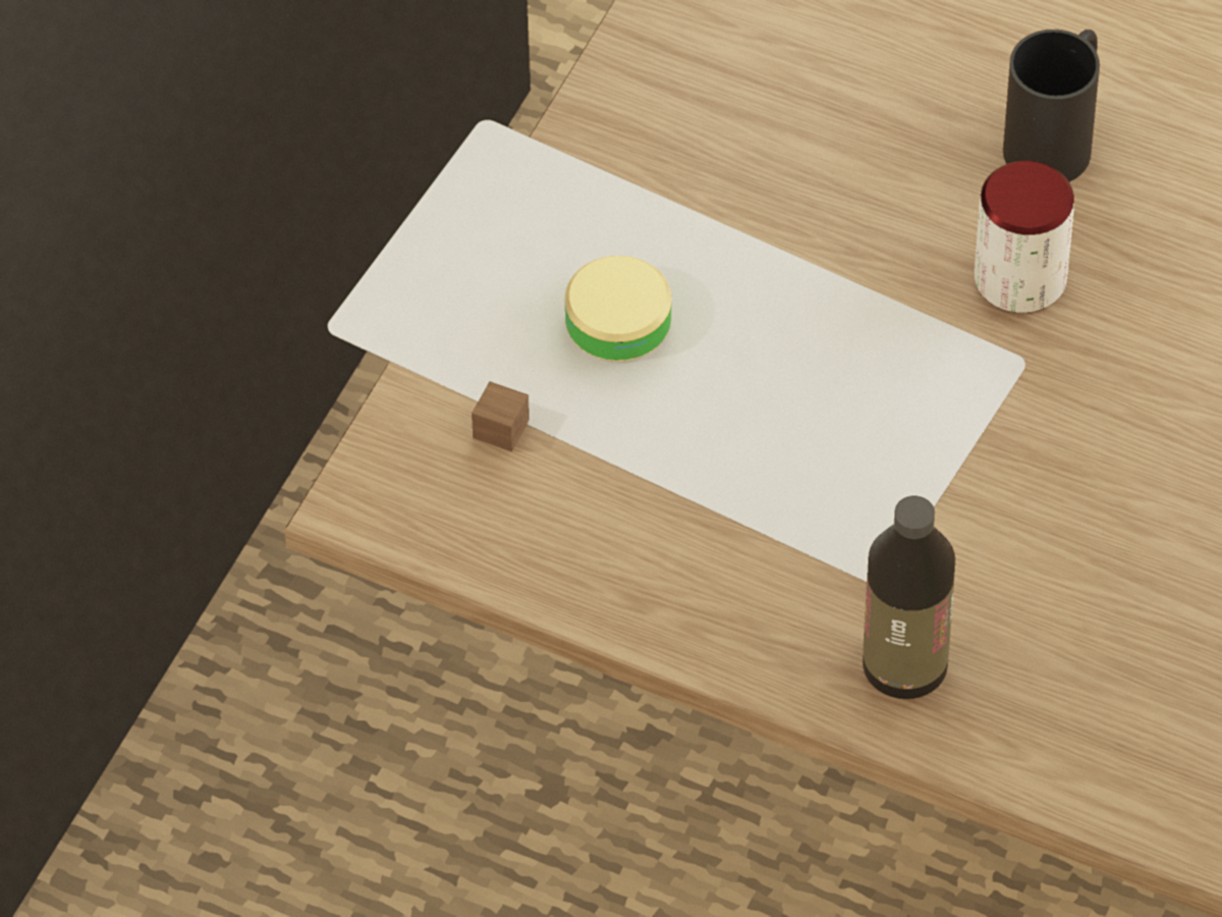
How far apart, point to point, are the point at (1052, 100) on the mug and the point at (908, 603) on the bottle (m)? 0.51m
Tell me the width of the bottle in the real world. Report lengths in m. 0.06m
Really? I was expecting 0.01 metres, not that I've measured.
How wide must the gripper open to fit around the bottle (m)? 0.06m
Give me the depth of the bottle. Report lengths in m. 3.98m
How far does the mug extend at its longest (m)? 0.11m
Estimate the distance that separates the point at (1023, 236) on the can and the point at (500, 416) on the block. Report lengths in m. 0.43m
